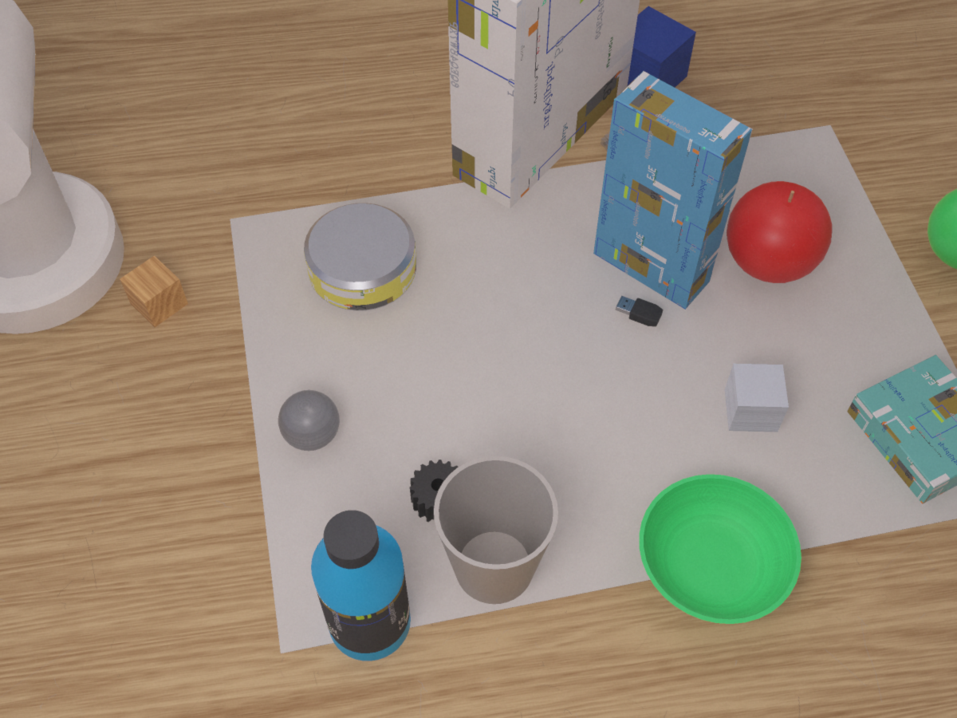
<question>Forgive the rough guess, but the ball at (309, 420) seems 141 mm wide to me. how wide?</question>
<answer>My estimate is 41 mm.</answer>
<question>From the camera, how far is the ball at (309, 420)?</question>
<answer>785 mm or so.</answer>
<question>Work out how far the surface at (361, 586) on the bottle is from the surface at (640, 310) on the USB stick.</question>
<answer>337 mm or so.</answer>
